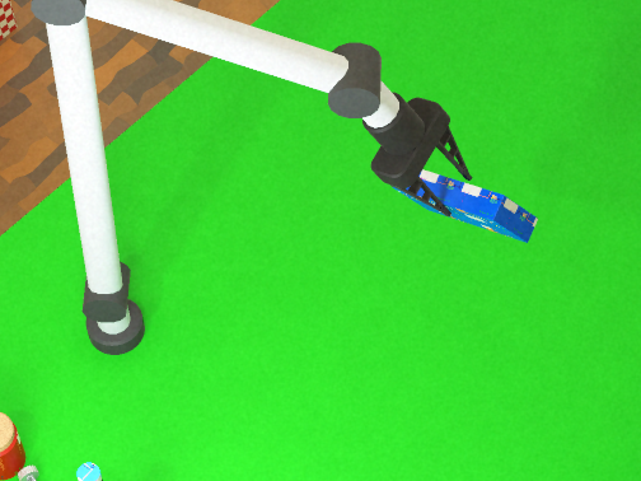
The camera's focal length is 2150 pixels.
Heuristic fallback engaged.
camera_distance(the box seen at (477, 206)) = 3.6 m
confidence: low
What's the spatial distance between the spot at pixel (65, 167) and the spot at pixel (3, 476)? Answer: 1.29 m
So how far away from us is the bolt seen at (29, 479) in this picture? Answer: 3.01 m
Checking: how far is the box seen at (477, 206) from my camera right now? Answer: 2.76 m
